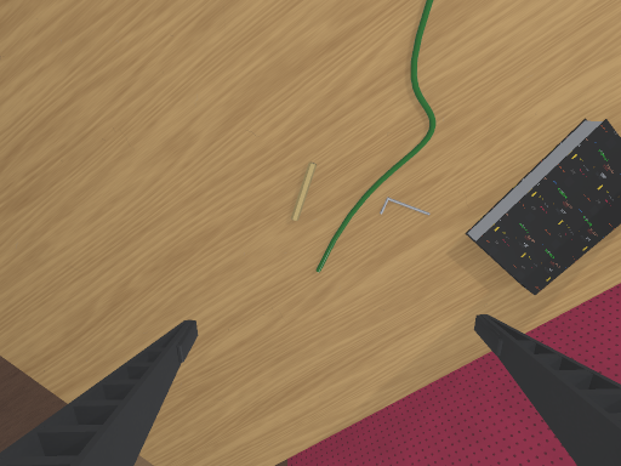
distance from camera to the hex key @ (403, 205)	36.6 centimeters
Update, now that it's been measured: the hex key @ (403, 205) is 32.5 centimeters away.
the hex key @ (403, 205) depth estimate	32.5 centimeters
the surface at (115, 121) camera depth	28.4 centimeters
